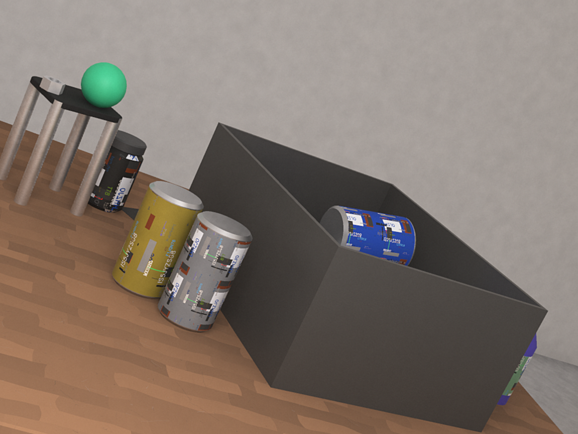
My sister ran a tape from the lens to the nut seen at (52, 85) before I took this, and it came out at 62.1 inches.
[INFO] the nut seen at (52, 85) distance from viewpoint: 62.1 inches.
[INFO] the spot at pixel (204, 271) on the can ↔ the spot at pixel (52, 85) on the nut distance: 16.6 inches.
